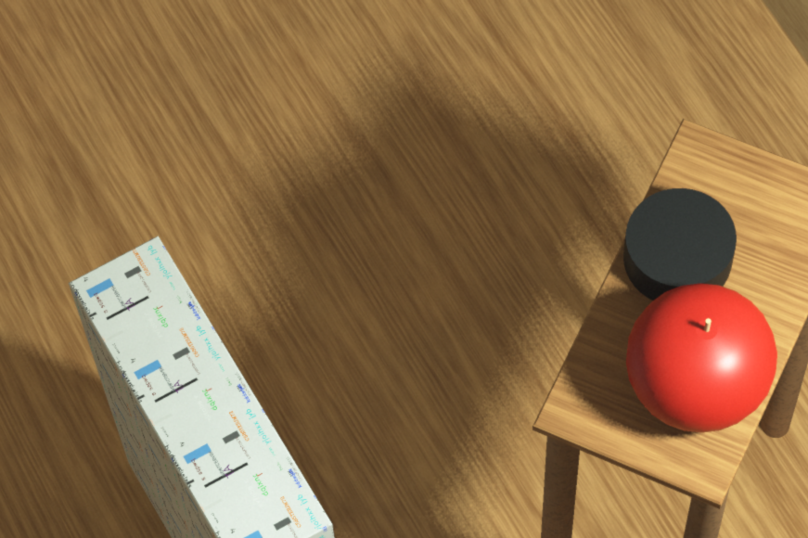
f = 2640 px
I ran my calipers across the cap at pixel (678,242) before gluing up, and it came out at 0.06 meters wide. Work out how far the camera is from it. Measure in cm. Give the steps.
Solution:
Actual size = 6.0 cm (as stated)
Edge pixels: (623, 252), (735, 229)
Size in the image = sqrt((735 - 623)^2 + (252 - 229)^2) = 114 px
Distance from the camera = focal length * actual size / size in the image = 2640 * 6.0 / 114 = 138.9 cm
